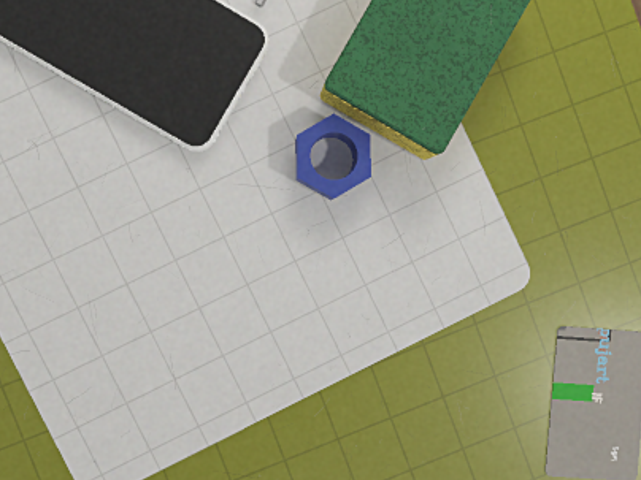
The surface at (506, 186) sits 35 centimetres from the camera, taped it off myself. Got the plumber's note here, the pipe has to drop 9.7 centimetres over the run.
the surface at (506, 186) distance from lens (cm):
35
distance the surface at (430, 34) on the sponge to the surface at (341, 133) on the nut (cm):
6.3
